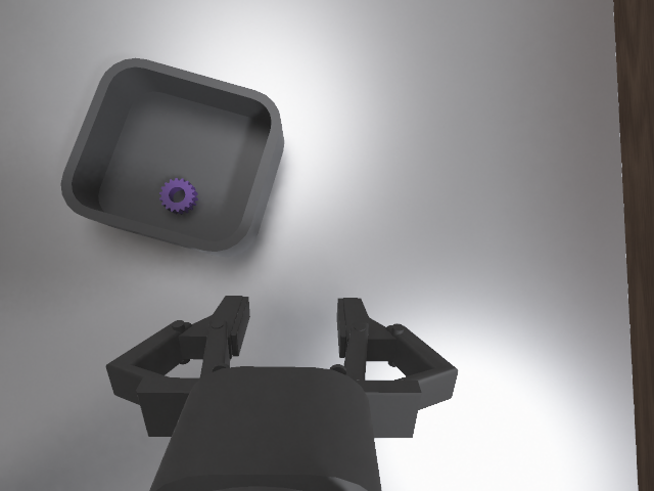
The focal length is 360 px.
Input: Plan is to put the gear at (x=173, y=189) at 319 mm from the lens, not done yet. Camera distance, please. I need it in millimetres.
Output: Somewhere near 270 mm.
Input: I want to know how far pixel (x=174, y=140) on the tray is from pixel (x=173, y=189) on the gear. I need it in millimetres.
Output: roughly 42 mm
